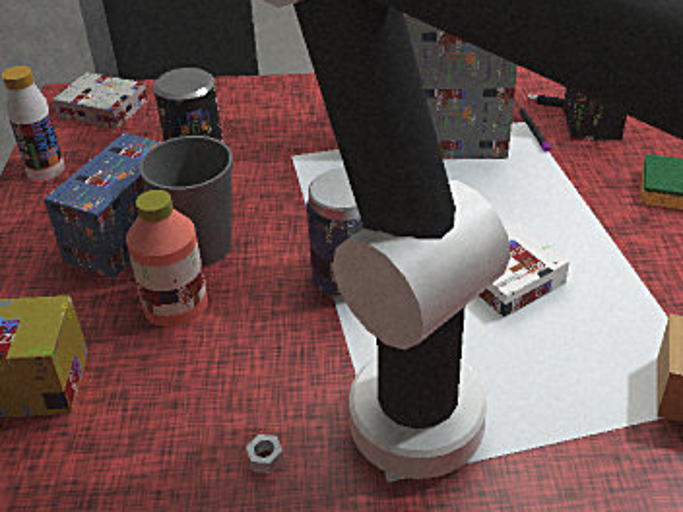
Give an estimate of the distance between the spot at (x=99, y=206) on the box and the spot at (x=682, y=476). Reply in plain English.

It comes to 57 cm.

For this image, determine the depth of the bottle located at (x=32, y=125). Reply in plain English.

About 95 cm from the camera.

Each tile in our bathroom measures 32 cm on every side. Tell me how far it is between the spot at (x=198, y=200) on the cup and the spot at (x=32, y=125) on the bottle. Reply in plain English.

The distance is about 27 cm.

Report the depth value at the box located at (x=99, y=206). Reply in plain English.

Somewhere near 82 cm.

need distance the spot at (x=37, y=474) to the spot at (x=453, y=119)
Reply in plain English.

Around 56 cm, point to point.

